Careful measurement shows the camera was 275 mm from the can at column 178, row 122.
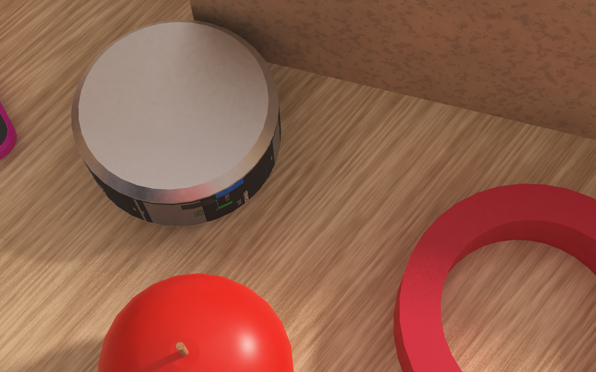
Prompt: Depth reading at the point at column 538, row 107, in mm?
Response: 294 mm

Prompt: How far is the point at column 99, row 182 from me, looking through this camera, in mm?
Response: 278 mm

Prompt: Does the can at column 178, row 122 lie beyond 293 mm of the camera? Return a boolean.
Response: False

